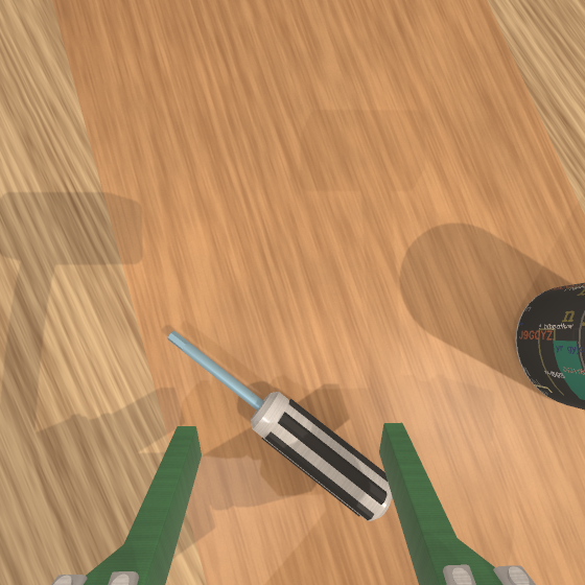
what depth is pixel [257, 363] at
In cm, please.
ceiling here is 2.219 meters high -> Approx. 17 cm
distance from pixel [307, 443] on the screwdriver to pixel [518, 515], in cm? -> Approx. 12.4 cm
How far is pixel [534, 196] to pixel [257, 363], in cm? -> Approx. 19.2 cm
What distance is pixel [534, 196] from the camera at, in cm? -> Approx. 18.7 cm
